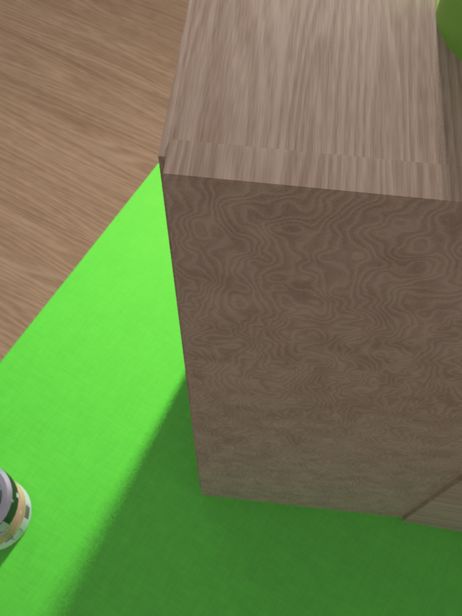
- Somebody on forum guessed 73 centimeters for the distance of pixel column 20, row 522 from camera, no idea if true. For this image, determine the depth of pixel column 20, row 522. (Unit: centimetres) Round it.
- 78 centimeters
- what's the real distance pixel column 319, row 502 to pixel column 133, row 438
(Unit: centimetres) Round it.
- 25 centimeters
